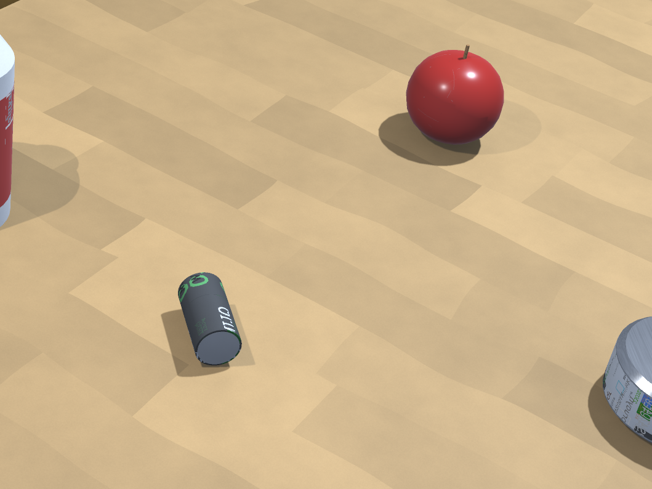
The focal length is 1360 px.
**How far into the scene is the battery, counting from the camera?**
734 mm.

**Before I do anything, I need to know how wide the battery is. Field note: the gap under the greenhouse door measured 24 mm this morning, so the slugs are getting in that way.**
25 mm.

